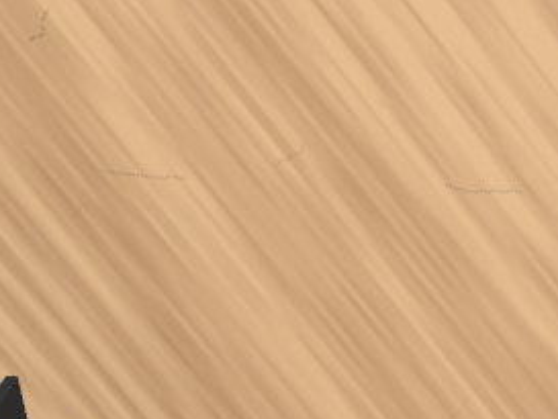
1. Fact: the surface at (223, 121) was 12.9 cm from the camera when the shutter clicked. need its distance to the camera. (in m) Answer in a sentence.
The camera is 0.129 m from the surface at (223, 121).
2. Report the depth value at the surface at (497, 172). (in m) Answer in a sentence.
The camera is 0.126 m from the surface at (497, 172).
